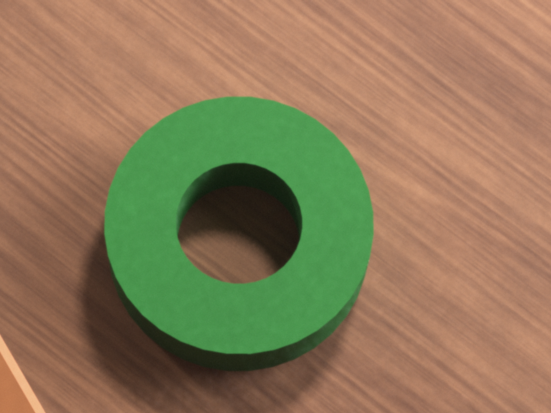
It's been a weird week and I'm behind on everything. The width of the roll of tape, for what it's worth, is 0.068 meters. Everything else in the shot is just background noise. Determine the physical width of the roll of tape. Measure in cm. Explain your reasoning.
Real size = 6.8 cm (from the question)
So the width is 6.8 cm.
